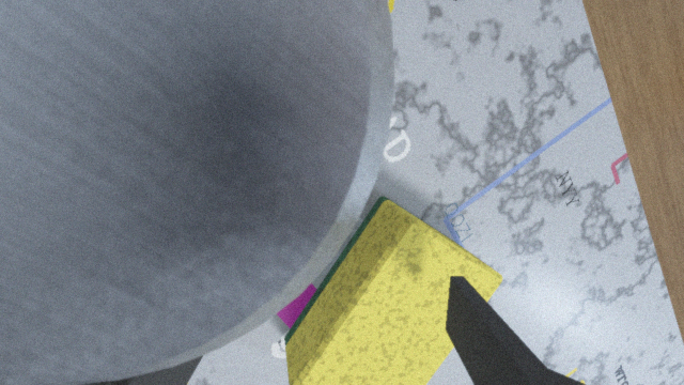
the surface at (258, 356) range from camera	7in.
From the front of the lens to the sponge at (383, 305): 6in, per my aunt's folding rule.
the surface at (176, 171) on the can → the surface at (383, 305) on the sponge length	5in.
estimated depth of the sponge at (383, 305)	6in.
